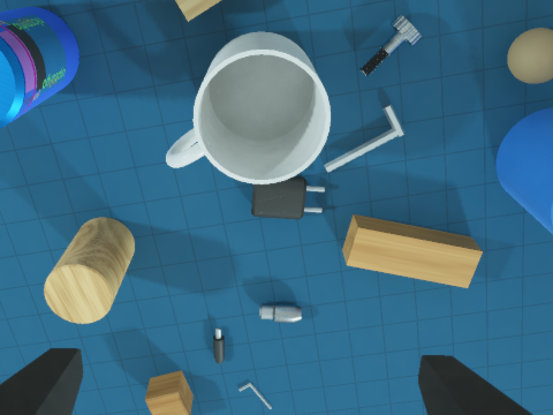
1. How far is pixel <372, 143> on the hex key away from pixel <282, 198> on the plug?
3.4 inches
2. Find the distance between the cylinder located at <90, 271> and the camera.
16.5 inches
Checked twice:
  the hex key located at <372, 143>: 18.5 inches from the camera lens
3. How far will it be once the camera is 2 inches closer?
16.5 inches
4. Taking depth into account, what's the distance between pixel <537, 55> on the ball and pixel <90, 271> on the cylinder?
14.1 inches
